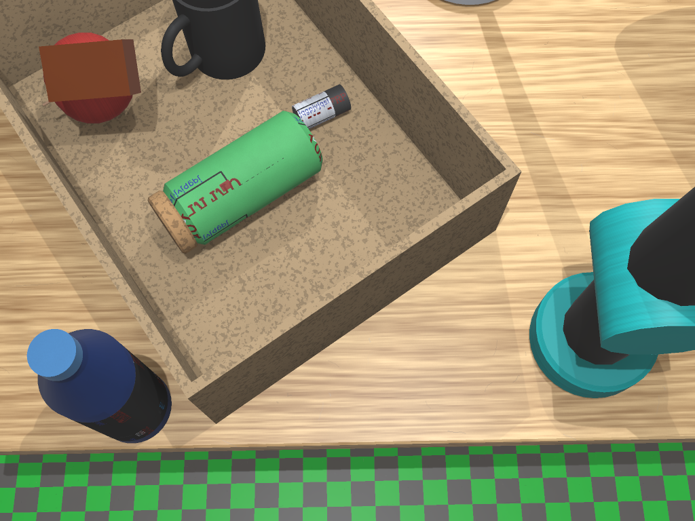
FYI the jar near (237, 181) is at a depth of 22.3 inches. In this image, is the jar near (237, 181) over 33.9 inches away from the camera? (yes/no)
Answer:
No.
